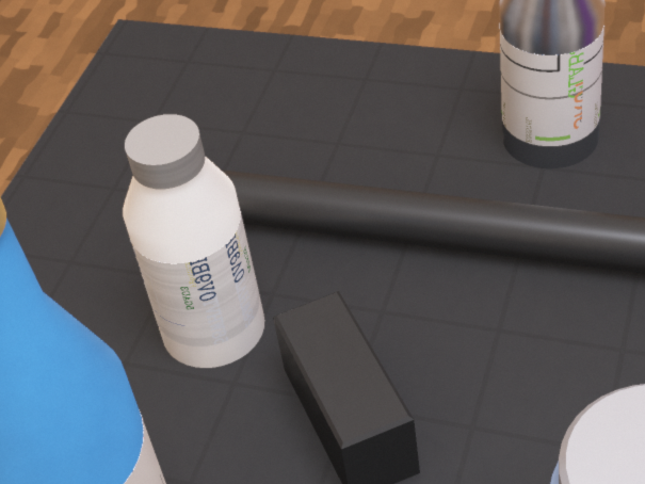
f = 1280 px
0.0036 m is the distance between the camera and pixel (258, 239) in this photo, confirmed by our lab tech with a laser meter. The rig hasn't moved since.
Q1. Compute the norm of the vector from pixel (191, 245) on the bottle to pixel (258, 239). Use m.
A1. 0.109 m

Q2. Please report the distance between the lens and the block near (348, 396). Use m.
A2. 0.499 m

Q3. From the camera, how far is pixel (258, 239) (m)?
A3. 0.0036 m can't be right. It looks like about 0.62 m.

